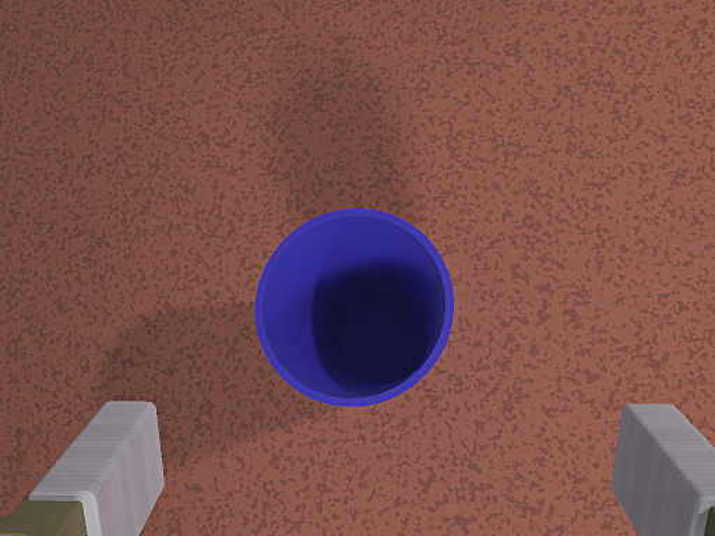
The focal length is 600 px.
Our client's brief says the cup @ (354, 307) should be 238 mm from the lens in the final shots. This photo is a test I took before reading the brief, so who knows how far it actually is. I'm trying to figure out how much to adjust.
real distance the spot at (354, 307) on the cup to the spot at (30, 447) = 200 mm
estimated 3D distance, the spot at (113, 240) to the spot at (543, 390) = 260 mm
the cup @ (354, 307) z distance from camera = 319 mm
